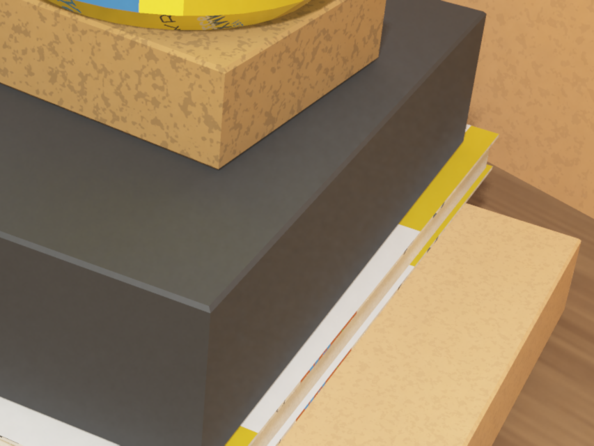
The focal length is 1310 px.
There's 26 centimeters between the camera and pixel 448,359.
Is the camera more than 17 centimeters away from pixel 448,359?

Yes.

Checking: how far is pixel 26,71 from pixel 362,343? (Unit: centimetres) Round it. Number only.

8

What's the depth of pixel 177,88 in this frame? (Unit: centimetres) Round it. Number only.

22

